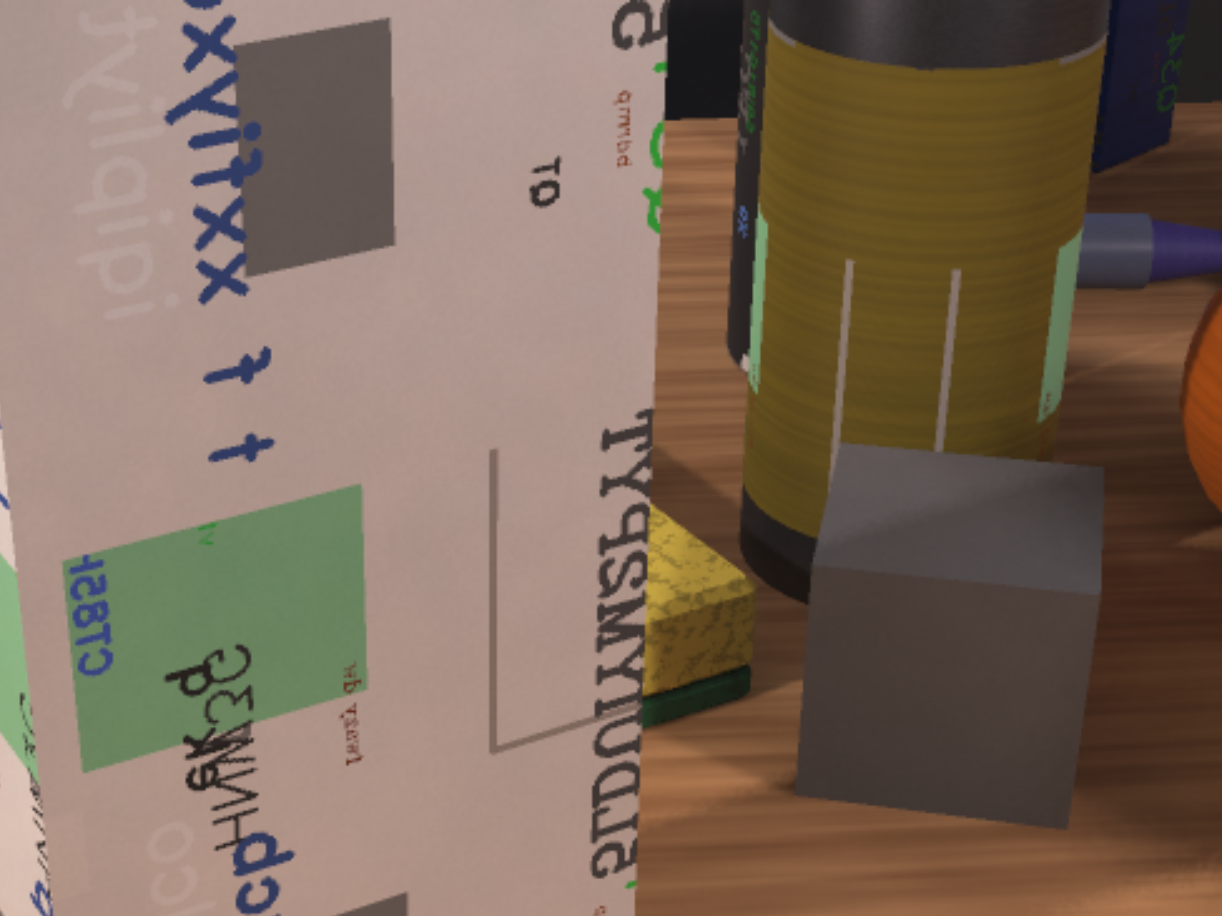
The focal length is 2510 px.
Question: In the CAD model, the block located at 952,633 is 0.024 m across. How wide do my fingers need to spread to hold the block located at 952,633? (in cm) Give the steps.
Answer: Real size = 2.4 cm (given)
No estimate is needed, so the answer is 2.4 cm.
